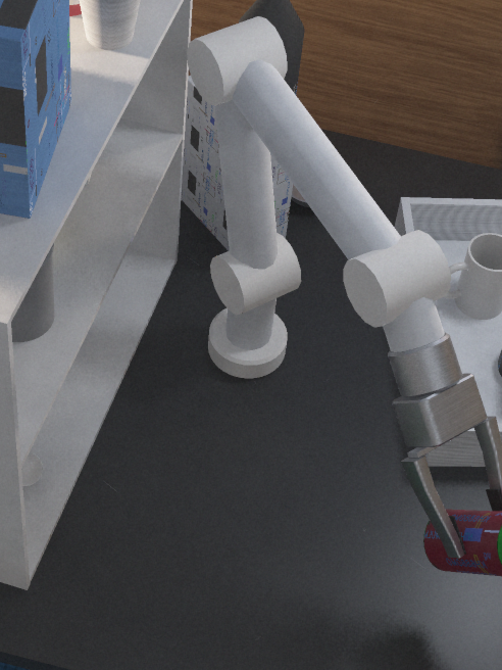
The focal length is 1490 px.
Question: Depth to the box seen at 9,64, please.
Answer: 124 centimeters

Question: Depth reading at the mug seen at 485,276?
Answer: 190 centimeters

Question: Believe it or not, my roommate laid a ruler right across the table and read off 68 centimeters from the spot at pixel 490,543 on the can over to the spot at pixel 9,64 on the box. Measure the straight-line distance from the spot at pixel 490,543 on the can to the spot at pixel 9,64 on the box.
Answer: 68 centimeters

